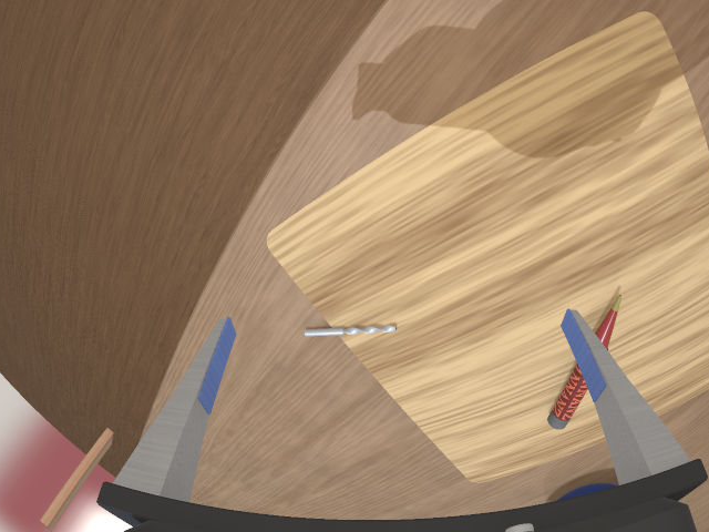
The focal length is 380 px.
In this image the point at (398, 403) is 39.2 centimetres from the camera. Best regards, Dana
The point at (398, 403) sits 39.2 centimetres from the camera.
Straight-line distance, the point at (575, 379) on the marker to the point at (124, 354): 287.9 centimetres.
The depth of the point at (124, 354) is 240.1 centimetres.
